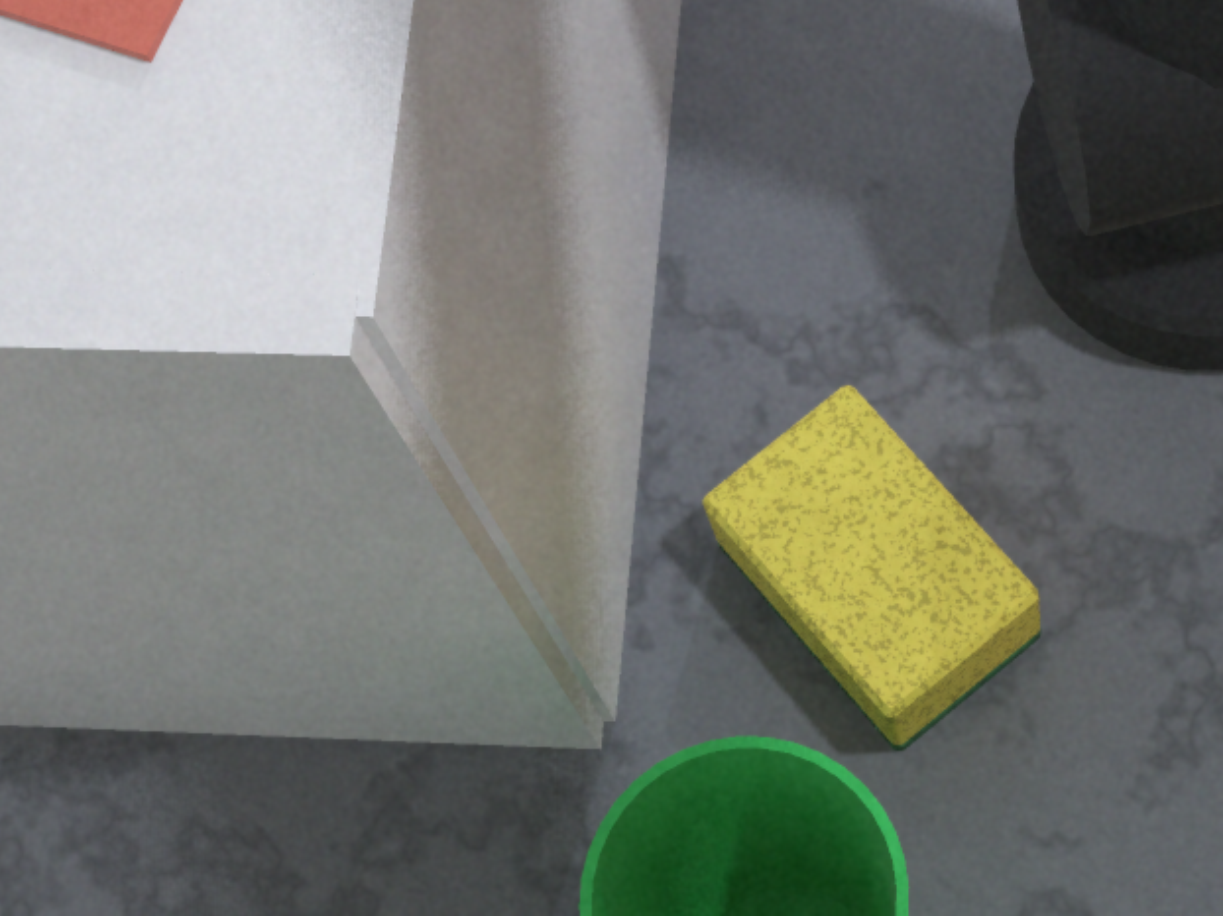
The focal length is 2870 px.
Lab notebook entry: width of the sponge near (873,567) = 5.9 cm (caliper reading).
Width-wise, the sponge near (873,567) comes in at 5.9 cm.
